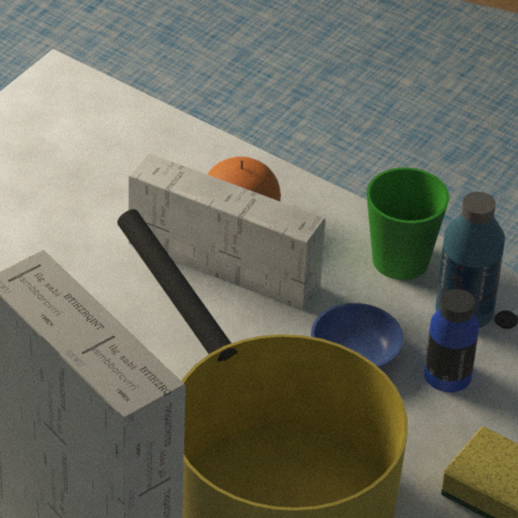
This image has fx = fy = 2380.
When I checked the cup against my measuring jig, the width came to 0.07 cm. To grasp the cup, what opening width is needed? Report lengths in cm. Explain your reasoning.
0.07 cm can't be right, so I'll go by the picture.
Distance ≈ 222.9 cm
Opposite edges: (369, 223), (441, 223)
Span in the image = 441 − 369 = 72 px
True span = distance × span in the image / focal length = 222.9 × 72 / 2380 = 6.7 cm
